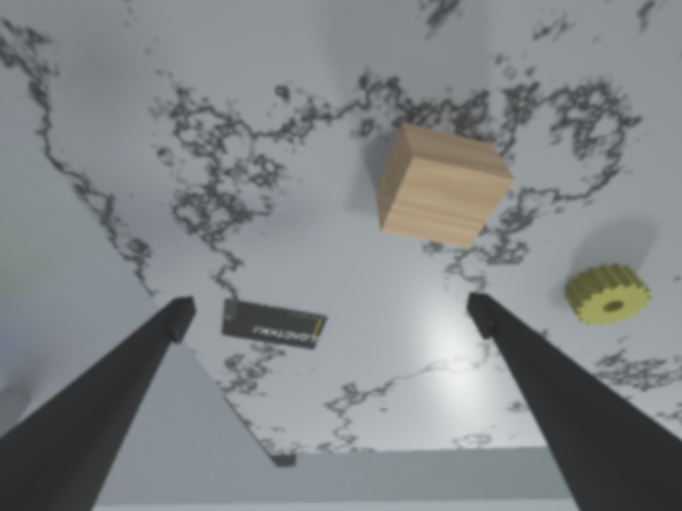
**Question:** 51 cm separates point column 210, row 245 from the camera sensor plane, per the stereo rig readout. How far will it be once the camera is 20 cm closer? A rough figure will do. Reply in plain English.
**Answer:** That would be 31 cm.

